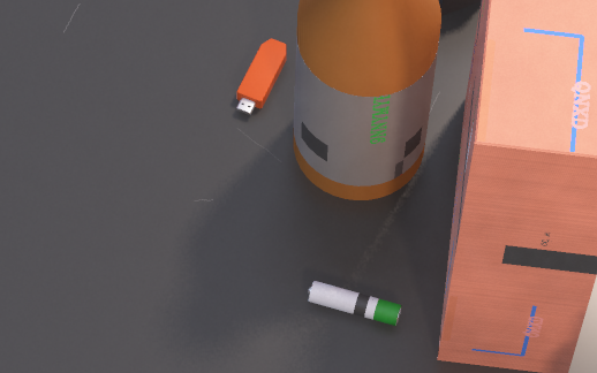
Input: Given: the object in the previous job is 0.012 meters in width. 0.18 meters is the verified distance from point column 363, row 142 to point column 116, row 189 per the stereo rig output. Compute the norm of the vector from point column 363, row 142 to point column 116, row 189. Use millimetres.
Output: 180 millimeters
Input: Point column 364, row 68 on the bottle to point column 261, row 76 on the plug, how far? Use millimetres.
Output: roughly 187 millimeters
